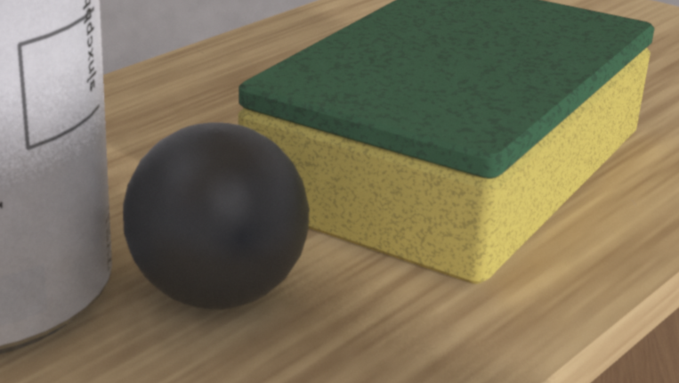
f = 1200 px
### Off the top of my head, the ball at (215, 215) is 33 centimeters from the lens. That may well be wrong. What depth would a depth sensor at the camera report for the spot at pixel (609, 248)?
29.2 centimeters, roughly.

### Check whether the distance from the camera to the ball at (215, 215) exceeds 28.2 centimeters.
no

